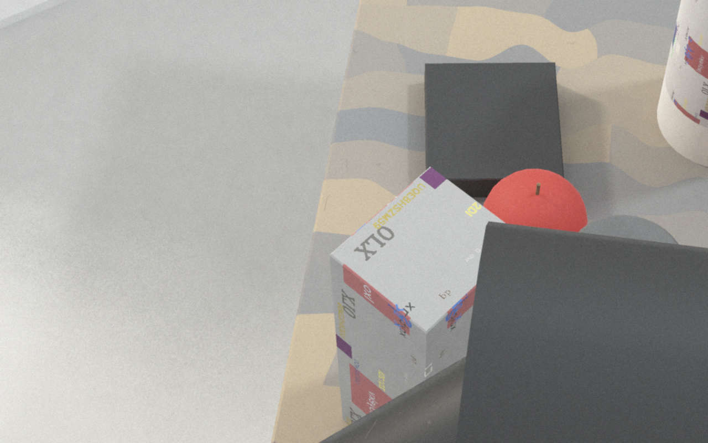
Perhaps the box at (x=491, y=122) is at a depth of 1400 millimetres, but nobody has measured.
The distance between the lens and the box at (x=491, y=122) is 1033 millimetres.
